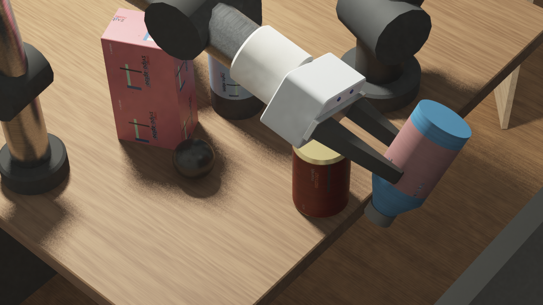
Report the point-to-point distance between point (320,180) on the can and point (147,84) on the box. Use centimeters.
26.1
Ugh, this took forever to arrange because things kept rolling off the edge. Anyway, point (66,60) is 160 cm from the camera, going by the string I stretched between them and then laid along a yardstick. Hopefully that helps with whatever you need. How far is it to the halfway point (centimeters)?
80
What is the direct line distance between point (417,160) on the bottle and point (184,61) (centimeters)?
48.4
